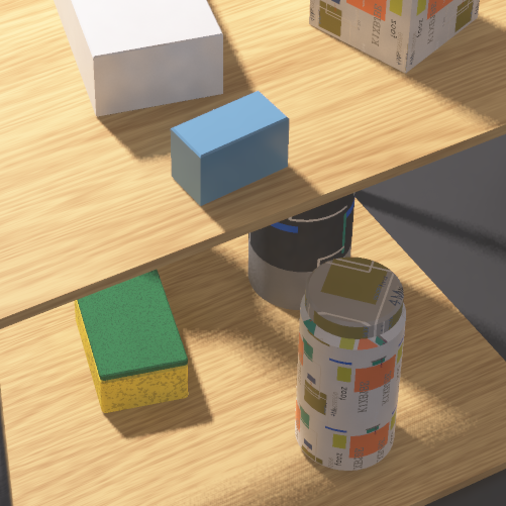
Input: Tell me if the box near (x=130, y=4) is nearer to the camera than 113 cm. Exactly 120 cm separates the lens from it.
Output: no
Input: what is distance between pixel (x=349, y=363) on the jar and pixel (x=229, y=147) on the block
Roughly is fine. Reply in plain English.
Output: Straight line: 30 cm.
